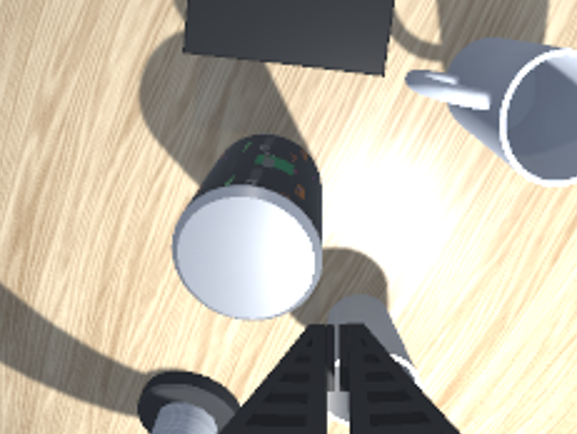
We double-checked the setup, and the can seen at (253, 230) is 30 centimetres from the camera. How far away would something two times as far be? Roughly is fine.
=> 60 centimetres
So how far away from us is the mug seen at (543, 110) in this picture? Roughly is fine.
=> 37 centimetres
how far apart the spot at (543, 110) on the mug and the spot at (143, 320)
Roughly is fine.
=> 43 centimetres
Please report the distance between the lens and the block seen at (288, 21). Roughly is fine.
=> 33 centimetres
